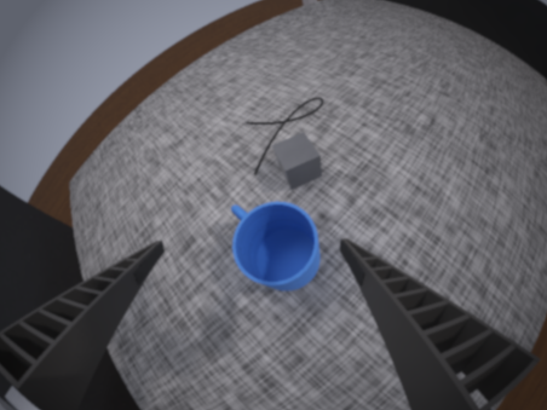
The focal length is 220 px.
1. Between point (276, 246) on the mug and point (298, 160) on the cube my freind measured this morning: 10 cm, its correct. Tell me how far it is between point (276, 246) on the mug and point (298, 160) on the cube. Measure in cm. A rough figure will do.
10 cm.
